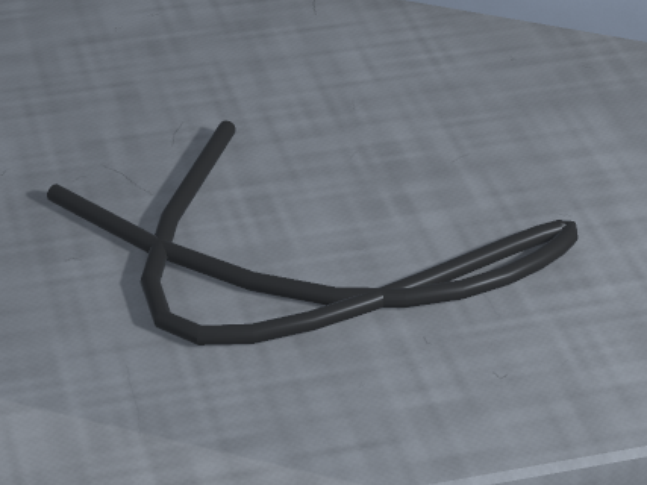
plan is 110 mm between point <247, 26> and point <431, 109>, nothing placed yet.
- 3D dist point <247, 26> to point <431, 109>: 82 mm
